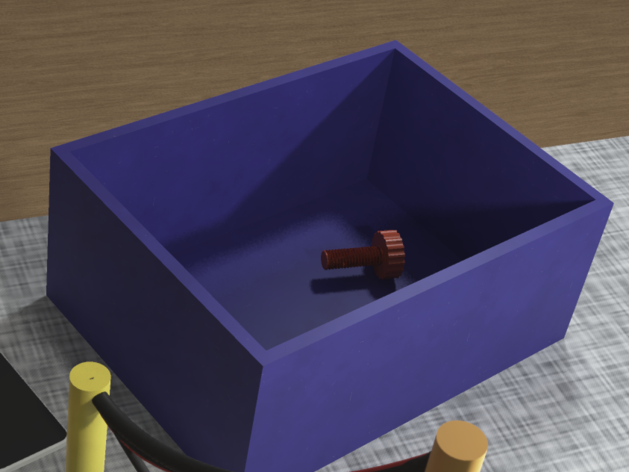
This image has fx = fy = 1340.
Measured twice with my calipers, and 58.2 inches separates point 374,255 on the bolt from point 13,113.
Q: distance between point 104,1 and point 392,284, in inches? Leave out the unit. 72.3
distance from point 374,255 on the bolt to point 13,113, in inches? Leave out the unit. 58.2
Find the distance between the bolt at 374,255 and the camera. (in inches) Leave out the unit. 52.4
